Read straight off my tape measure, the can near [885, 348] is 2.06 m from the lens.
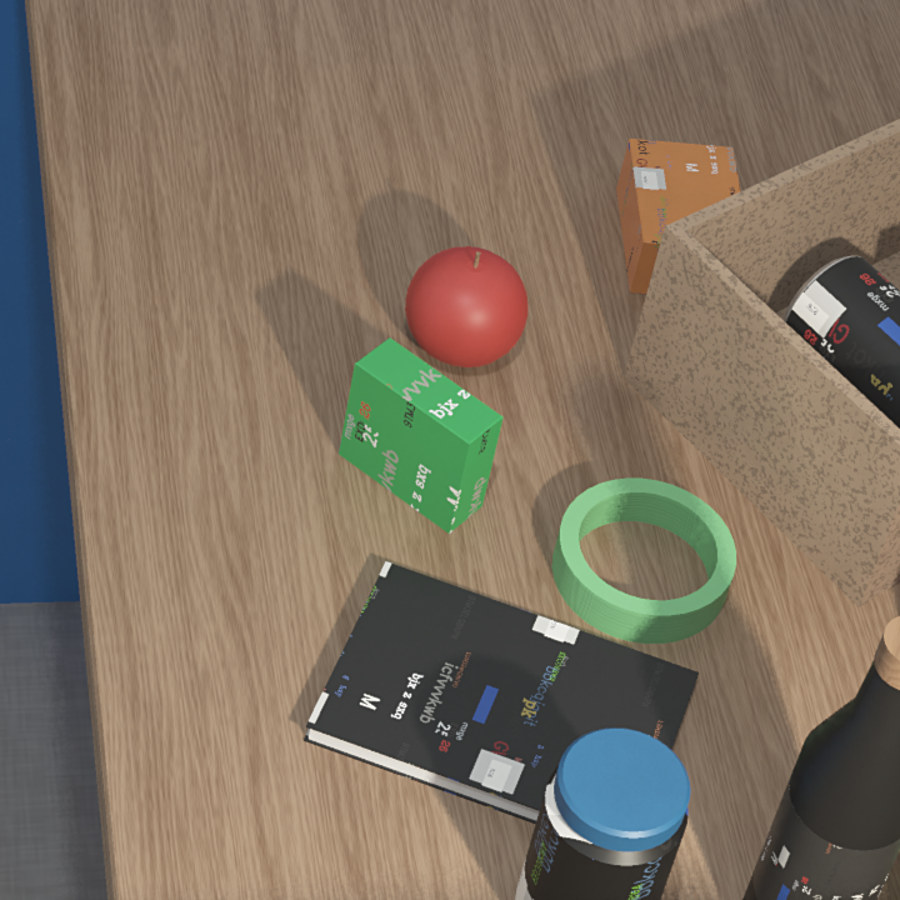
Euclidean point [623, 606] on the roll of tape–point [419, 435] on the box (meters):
0.18
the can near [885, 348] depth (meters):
2.06
